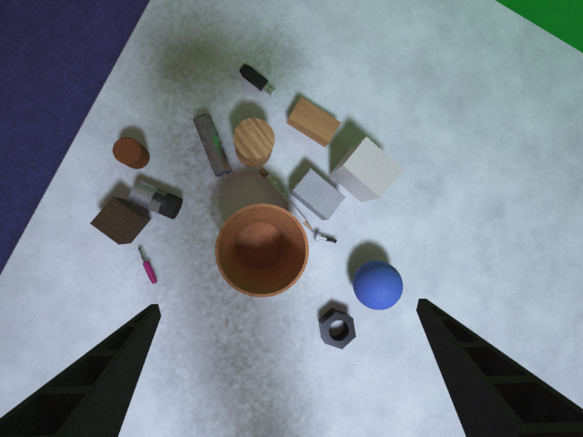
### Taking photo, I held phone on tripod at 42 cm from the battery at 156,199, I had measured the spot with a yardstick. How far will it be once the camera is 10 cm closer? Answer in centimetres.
32

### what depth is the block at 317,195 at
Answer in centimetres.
44.3

